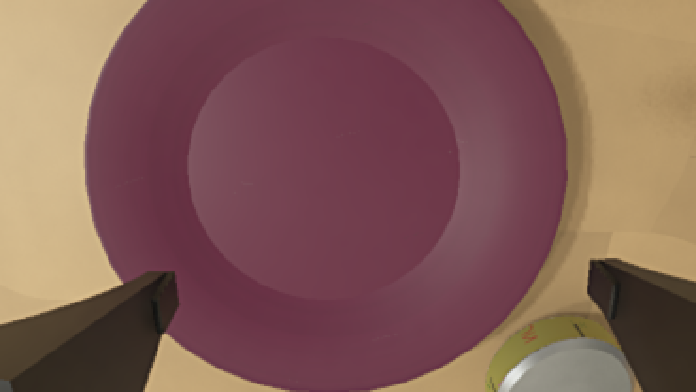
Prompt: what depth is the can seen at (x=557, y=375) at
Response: Roughly 0.318 m.

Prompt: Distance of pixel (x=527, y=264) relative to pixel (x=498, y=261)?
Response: Roughly 0.015 m.

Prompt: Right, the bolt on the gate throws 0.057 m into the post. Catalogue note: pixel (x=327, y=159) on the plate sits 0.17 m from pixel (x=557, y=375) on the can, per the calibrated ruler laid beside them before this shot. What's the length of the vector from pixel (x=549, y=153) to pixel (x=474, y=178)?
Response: Roughly 0.041 m.

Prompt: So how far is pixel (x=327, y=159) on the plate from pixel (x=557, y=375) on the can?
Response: 0.17 m.

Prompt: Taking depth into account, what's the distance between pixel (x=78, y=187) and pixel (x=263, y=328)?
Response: Roughly 0.129 m.

